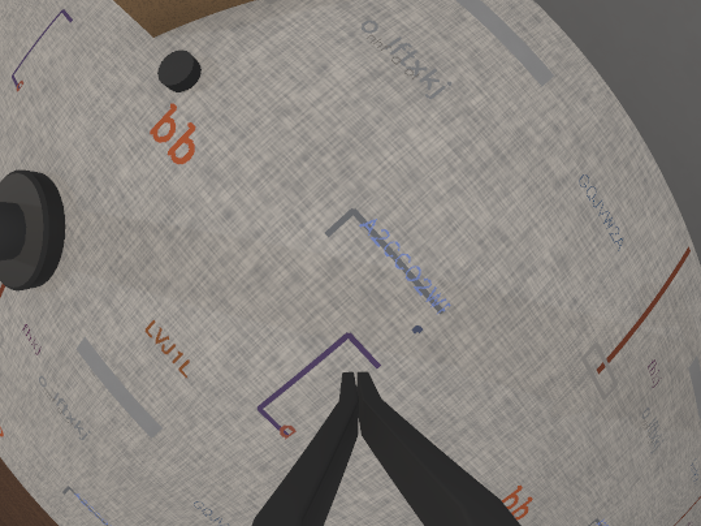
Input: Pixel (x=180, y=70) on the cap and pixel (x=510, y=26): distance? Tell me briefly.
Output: The distance is about 21.1 cm.
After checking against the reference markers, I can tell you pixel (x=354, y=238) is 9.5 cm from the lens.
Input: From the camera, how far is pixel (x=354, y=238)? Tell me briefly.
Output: I'll go with the given 9.5 cm.
